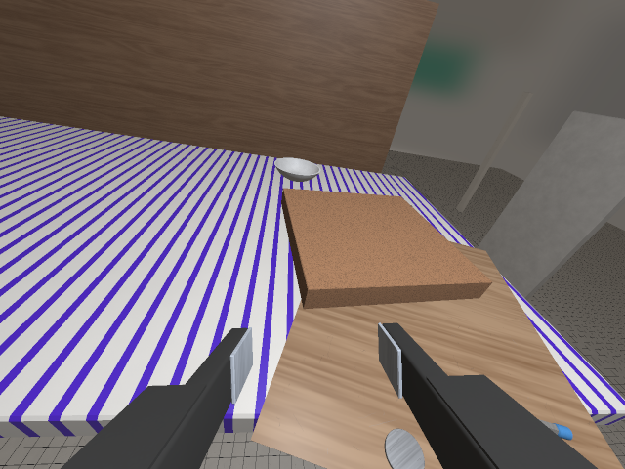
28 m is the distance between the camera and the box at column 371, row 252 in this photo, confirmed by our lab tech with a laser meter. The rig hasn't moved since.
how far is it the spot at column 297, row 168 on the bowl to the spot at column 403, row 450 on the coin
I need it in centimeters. Approximately 48.2 cm.
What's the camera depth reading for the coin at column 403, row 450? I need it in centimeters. Approximately 15.7 cm.
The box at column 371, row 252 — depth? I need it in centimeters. About 28.5 cm, going by the photo. Is 28 m a typo?
